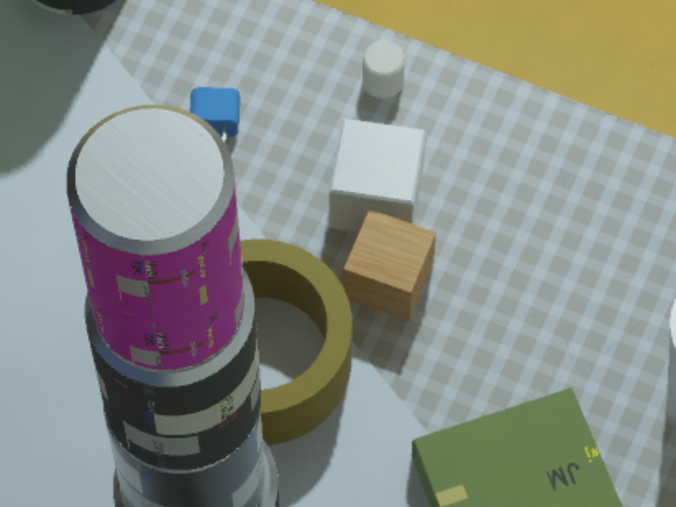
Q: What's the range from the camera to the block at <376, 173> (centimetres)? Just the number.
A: 138.4
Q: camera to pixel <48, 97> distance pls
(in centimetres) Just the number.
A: 145.8
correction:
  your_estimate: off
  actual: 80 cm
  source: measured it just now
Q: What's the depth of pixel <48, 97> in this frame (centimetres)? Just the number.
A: 80
